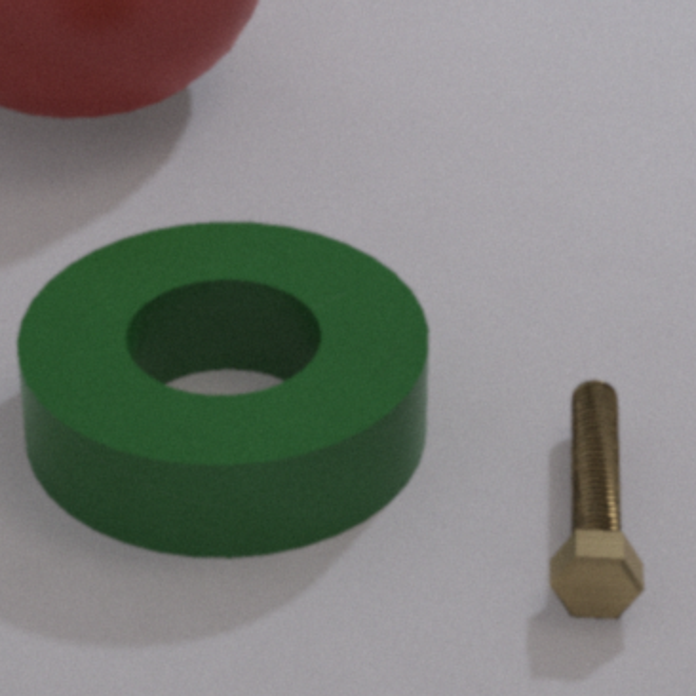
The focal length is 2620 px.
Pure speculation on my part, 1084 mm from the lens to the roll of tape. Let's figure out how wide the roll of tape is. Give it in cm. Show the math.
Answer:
Depth ≈ 41.8 cm
Endpoints: (21, 389), (426, 389)
Span in pixels = 426 − 21 = 405 px
Real span = depth × span in pixels ÷ focal length = 41.8 × 405 ÷ 2620 = 6.5 cm
